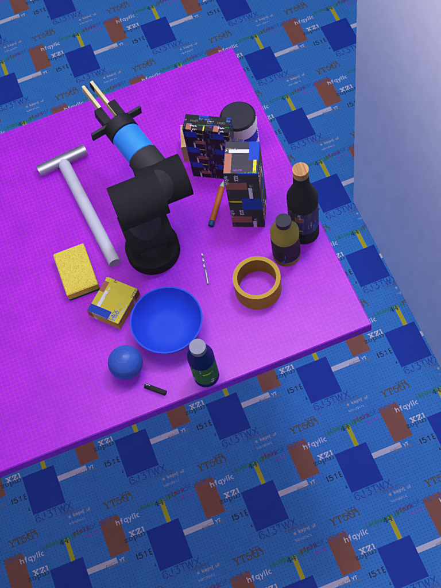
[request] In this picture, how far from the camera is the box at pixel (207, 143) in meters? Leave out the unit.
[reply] 2.08
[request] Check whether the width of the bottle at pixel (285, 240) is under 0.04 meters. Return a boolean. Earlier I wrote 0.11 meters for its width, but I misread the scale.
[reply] False.
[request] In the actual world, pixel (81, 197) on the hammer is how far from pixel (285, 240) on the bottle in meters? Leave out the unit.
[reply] 0.46
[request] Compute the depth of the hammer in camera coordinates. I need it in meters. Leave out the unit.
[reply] 2.18
